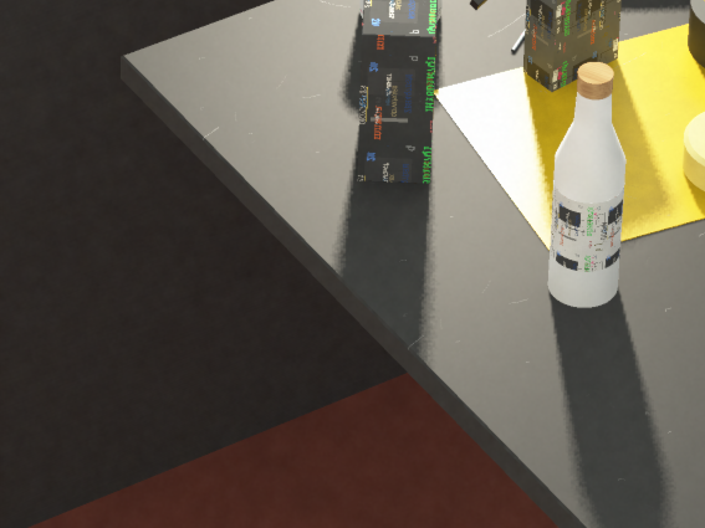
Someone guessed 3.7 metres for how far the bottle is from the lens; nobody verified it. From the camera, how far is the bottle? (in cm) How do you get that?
Physical size ≈ 5.9 cm
Edges: (553, 182), (623, 187)
Apparent size = √((623 − 553)² + (187 − 182)²) = 70 px
Focal length ≈ 5890 px
Distance = focal length × physical size ÷ apparent size = 5890 × 5.9 ÷ 70 = 496.4 cm
